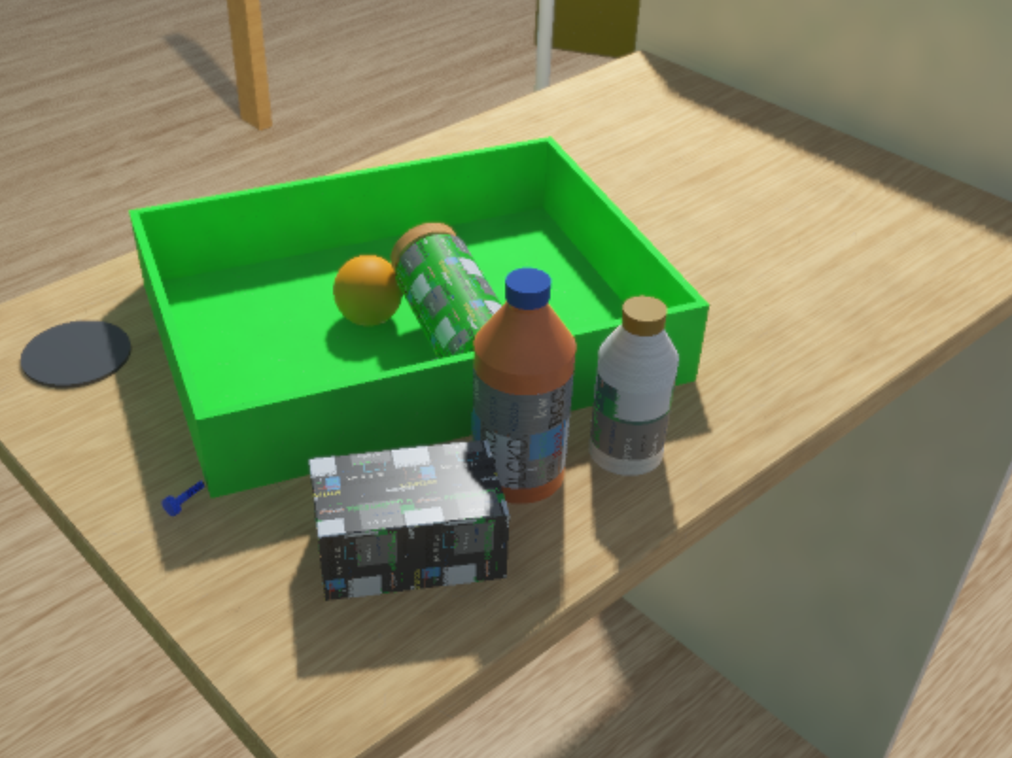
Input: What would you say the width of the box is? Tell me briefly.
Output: Maybe 12.4cm.
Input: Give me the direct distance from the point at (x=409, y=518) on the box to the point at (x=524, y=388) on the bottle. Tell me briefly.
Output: Close to 11.7cm.
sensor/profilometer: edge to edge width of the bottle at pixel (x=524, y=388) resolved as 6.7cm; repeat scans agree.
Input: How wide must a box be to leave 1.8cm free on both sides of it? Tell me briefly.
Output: Going by the figure you gave, it's 10.3cm.
